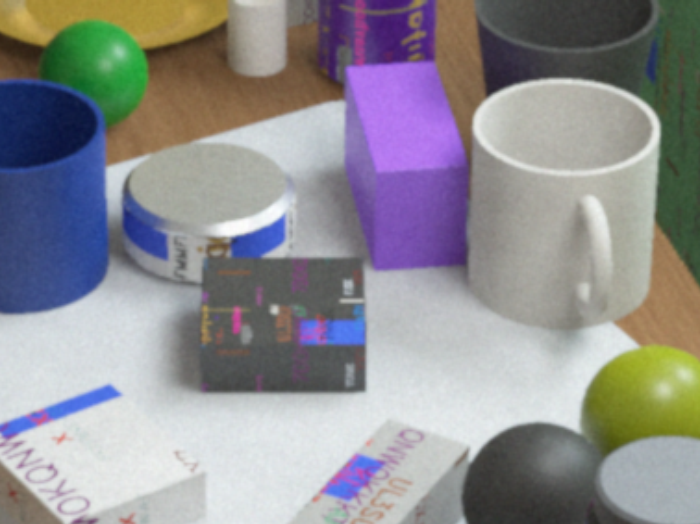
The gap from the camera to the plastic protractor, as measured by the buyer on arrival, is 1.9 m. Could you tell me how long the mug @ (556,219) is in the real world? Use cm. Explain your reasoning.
Depth: about 179.1 cm
Edge pixels: (559, 329), (567, 81)
Size in pixels = sqrt((567 - 559)^2 + (329 - 81)^2) = 248 px
Focal length: about 3730 px
Physical size = depth * size in pixels / focal length = 179.1 * 248 / 3730 = 11.9 cm
